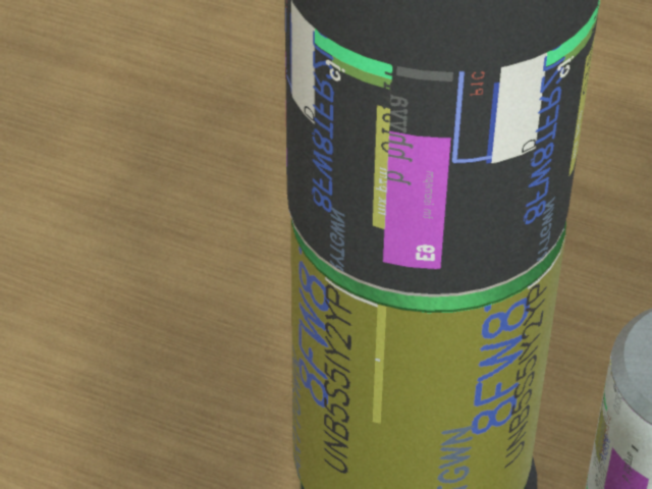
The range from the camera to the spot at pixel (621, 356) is 59.1 centimeters.
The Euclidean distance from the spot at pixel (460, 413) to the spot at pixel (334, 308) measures 4.8 centimeters.
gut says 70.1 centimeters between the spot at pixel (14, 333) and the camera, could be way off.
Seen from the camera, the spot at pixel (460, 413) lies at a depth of 45.9 centimeters.
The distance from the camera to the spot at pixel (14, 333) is 76 centimeters.
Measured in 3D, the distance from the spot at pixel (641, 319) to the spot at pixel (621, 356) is 1.9 centimeters.
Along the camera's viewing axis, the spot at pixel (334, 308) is 44.2 centimeters out.
